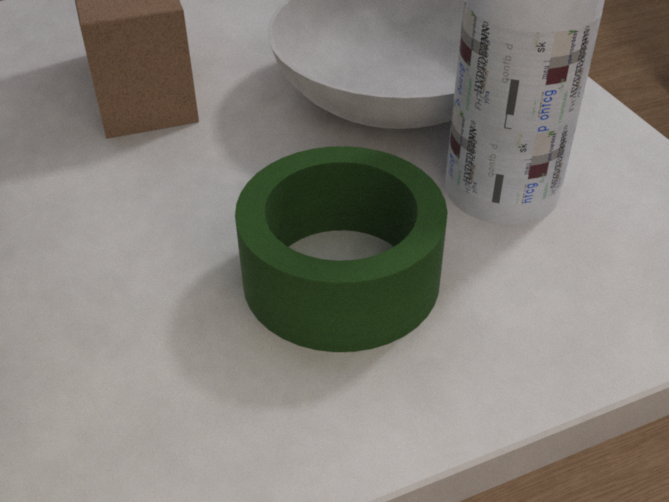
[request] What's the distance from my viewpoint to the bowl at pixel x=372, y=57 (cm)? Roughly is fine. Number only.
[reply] 60
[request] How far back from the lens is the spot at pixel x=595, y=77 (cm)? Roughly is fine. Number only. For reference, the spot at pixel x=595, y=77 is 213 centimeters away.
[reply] 213
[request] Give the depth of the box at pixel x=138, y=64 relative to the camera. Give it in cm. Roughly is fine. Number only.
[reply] 51
